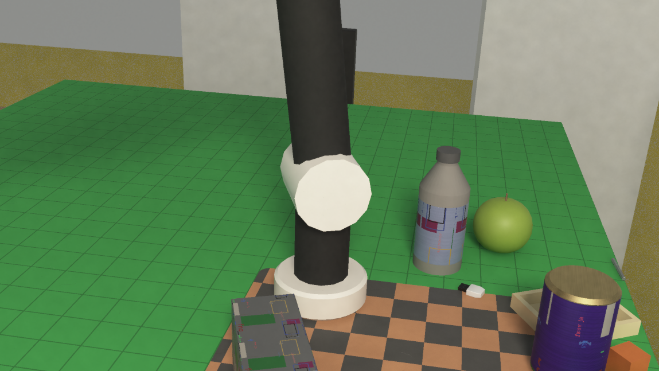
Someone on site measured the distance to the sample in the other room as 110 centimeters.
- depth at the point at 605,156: 229 centimeters
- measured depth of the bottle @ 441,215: 89.9 centimeters
